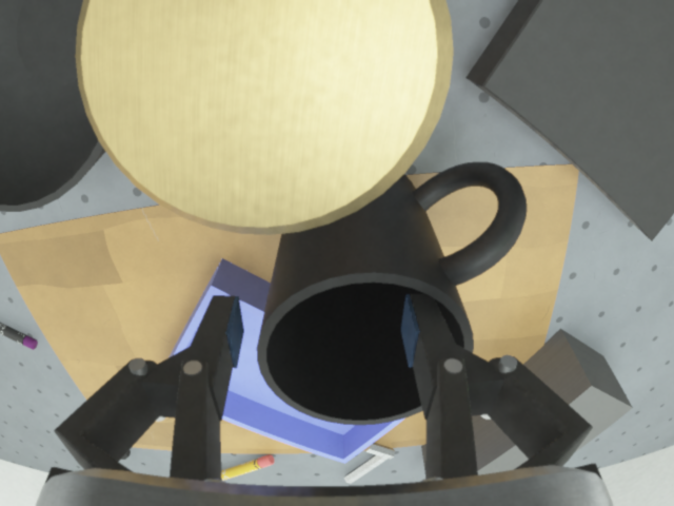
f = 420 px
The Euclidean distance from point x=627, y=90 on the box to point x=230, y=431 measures 34 cm.
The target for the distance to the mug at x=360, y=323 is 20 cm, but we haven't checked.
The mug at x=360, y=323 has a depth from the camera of 19 cm.
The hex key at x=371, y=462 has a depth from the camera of 31 cm.
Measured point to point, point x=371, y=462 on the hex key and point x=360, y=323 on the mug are 19 cm apart.
